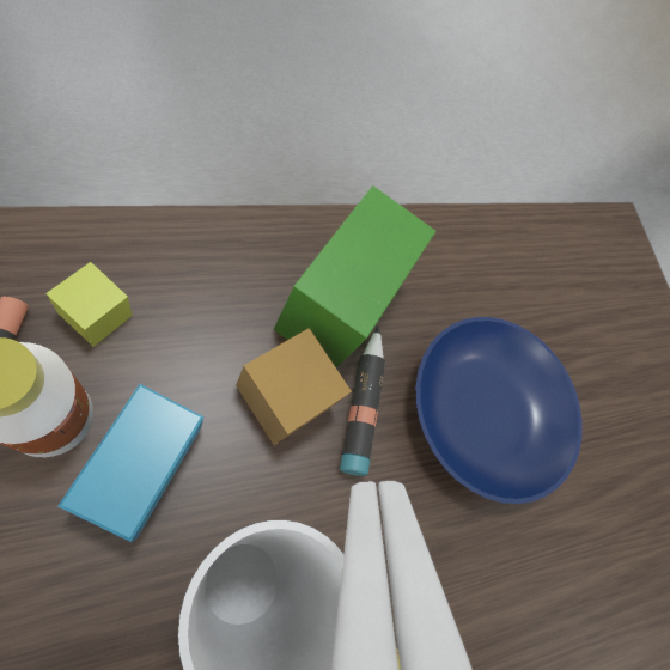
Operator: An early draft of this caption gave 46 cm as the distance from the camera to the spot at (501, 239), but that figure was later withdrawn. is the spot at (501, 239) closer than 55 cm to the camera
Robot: yes
